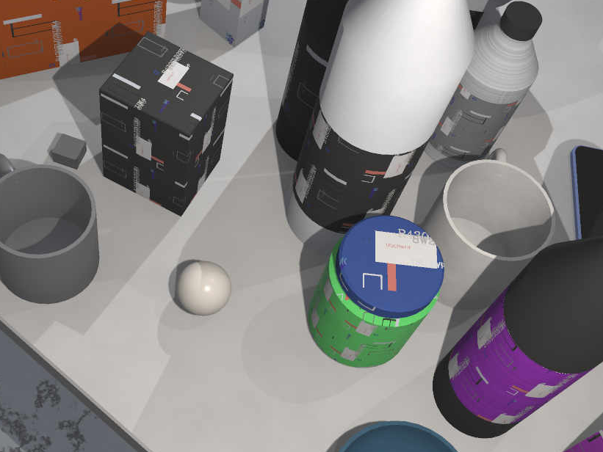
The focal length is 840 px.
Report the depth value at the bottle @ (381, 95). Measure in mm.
534 millimeters
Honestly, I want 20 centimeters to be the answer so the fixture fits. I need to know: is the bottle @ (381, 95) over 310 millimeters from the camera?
Yes
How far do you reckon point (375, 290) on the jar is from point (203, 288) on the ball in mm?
137 millimeters
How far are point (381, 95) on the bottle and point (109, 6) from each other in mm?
307 millimeters
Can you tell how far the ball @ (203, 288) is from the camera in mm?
638 millimeters
